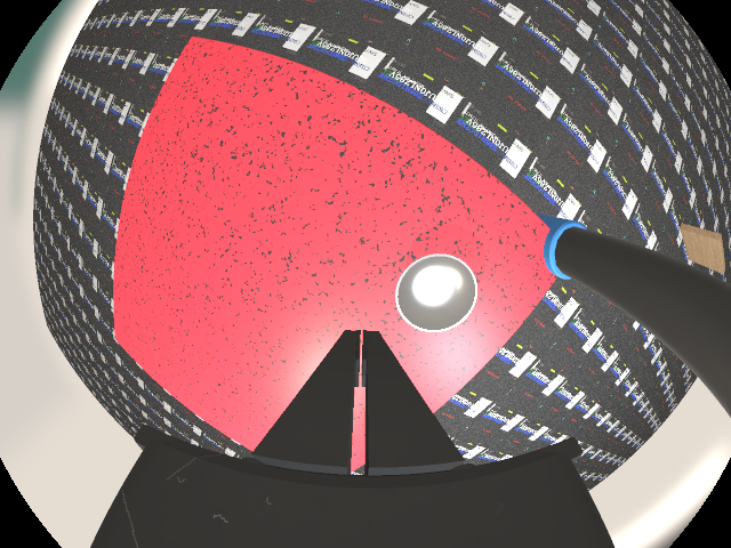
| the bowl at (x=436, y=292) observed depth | 34 centimeters |
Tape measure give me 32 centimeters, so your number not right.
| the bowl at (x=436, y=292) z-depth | 32 centimeters |
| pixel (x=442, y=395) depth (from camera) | 38 centimeters |
